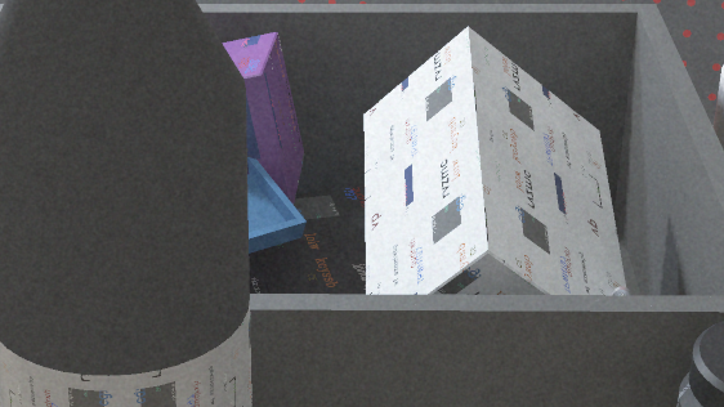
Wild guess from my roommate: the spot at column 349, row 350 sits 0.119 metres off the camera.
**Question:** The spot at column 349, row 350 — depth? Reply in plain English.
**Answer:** 0.621 metres or so.

